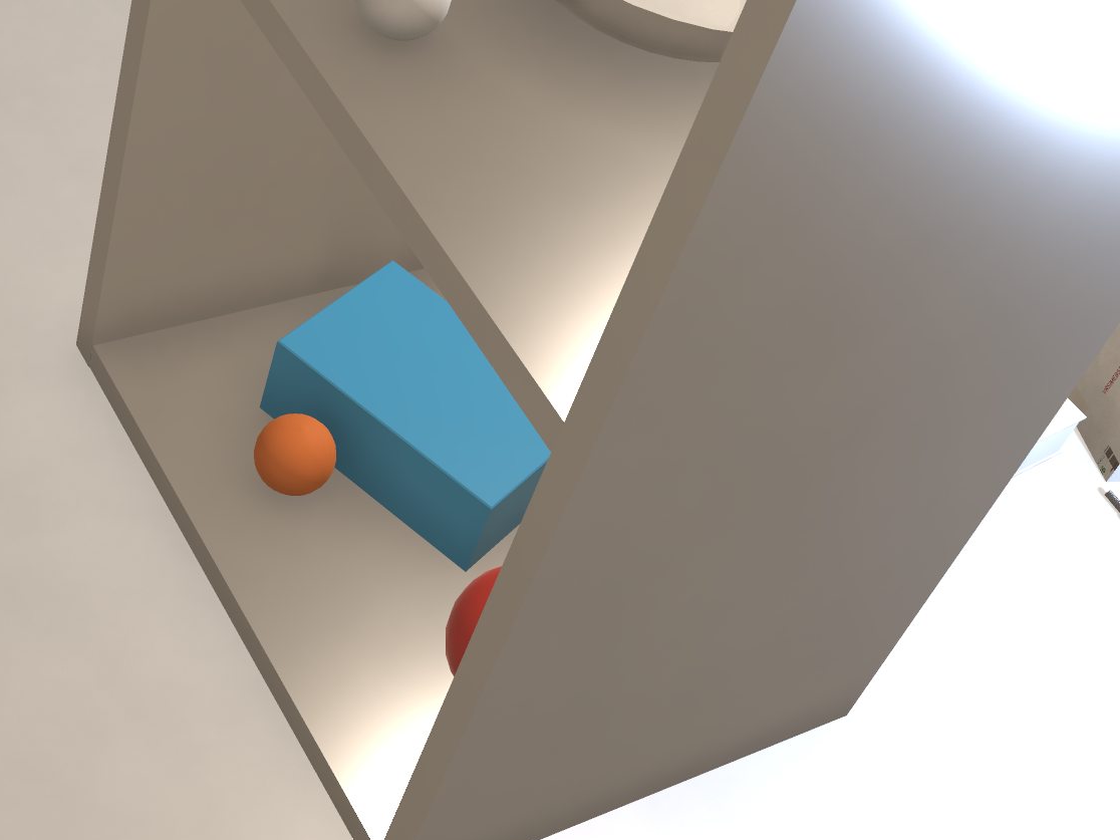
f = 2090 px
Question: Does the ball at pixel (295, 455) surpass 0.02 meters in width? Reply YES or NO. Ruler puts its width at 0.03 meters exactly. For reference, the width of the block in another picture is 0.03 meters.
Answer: YES

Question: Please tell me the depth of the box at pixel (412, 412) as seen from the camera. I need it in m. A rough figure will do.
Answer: 0.78 meters

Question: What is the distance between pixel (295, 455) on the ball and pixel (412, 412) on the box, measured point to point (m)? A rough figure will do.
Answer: 0.05 meters

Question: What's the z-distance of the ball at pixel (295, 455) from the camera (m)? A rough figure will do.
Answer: 0.77 meters

